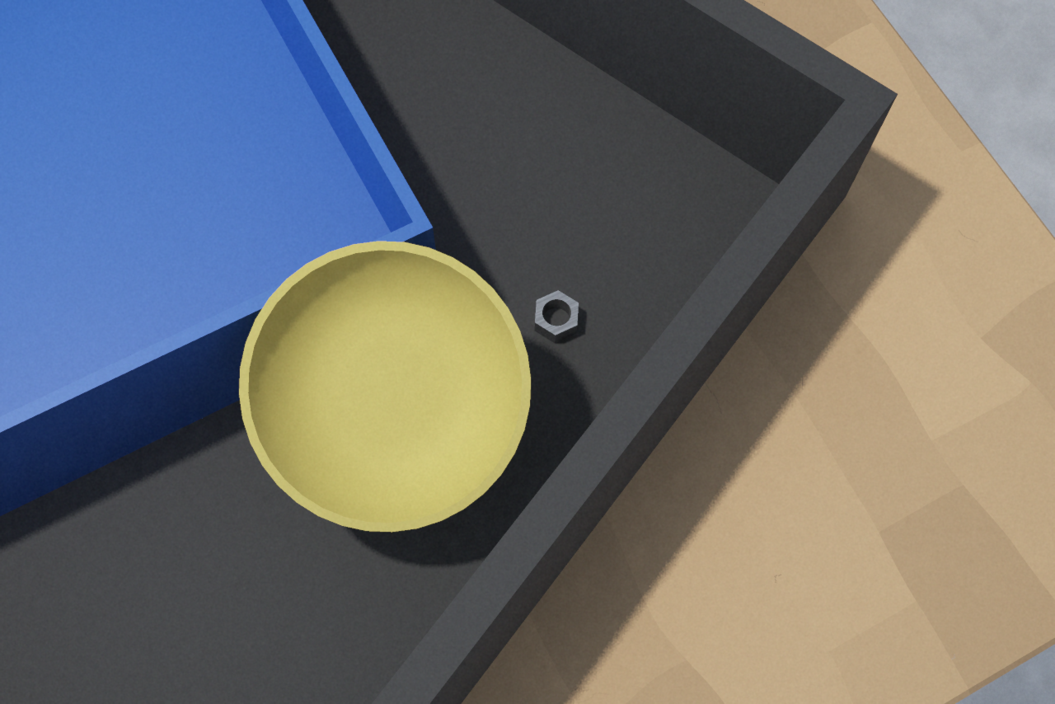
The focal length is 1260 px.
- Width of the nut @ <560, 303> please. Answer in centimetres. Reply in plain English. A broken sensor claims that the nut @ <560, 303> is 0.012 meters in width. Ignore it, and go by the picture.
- roughly 1.6 cm
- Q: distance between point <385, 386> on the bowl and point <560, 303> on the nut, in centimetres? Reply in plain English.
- Looks like 8.4 cm.
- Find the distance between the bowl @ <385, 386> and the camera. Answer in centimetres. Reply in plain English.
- Around 43.4 cm.
